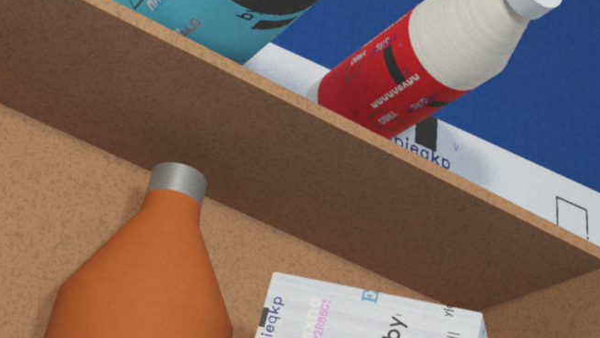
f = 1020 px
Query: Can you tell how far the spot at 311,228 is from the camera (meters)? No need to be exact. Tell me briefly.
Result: The scene depth at the spot at 311,228 is 0.61 m.
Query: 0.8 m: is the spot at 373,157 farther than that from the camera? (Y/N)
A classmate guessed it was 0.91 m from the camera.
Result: N.
